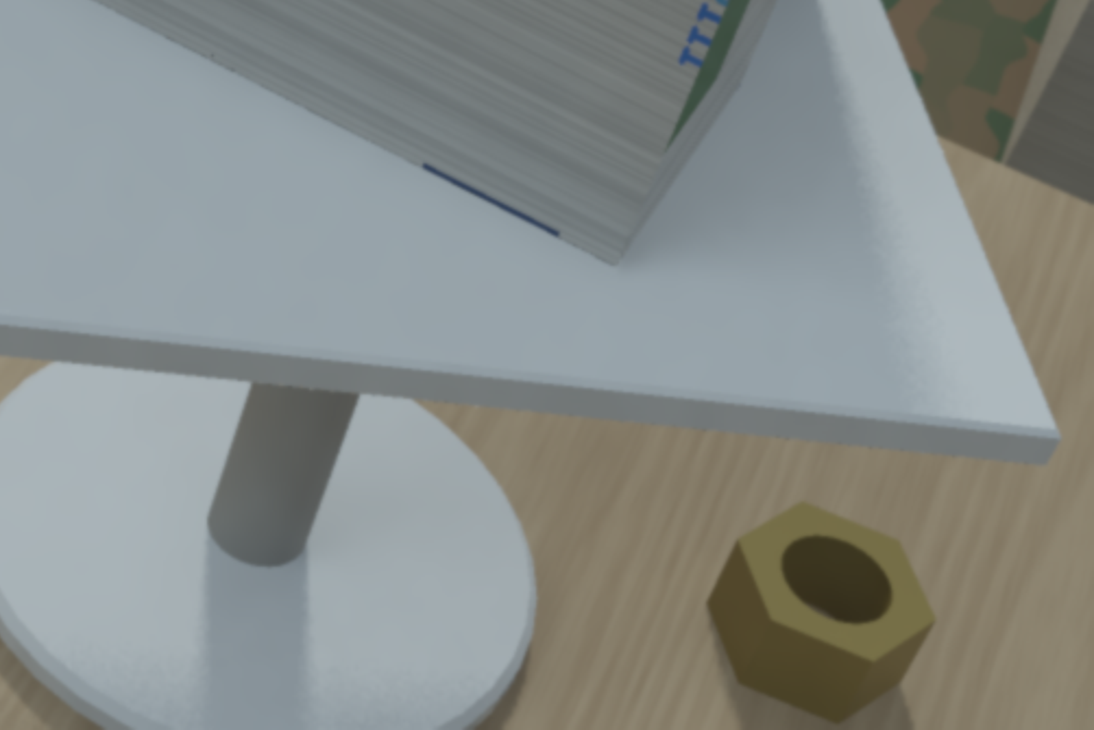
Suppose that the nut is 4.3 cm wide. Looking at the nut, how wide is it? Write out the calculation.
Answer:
Actual span: about 4.3 cm (given)
There's nothing to calculate: the width is 4.3 cm.
